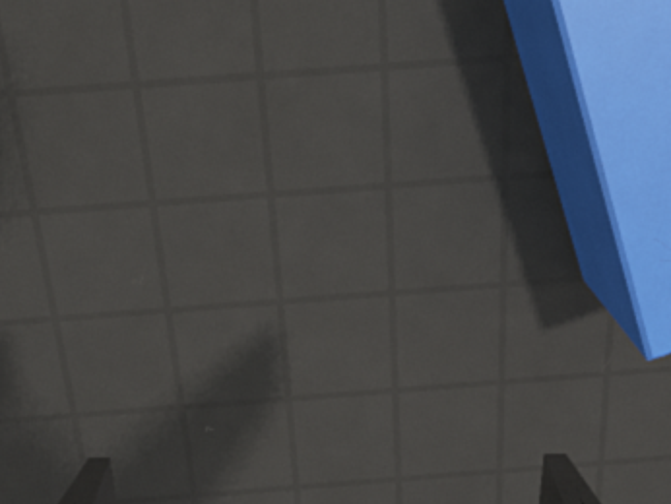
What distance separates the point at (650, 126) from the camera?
207 mm

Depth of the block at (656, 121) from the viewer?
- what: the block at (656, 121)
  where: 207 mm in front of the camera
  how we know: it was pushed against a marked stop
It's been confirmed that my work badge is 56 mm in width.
207 mm

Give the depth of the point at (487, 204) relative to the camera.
269 mm

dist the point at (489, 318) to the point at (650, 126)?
92 mm

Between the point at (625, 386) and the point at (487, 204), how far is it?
78 mm

